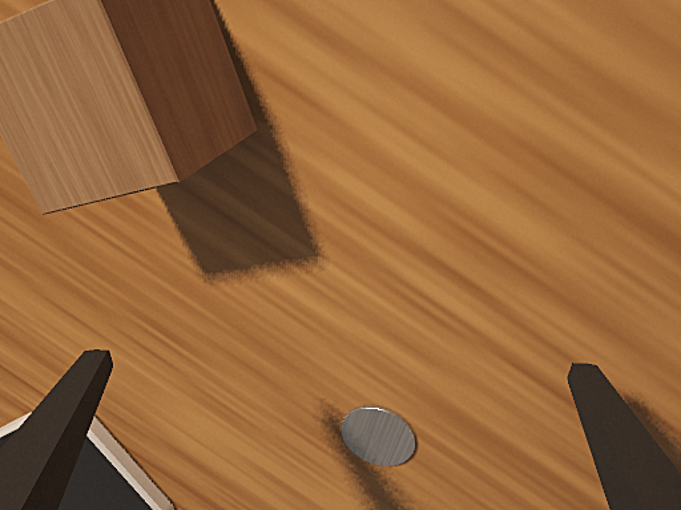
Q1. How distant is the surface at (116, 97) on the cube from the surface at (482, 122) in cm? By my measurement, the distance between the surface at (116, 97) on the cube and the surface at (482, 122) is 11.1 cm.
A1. 11.1 cm

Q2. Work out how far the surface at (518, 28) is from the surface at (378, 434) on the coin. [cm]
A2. about 17.5 cm

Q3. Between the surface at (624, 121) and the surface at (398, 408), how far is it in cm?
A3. about 14.6 cm

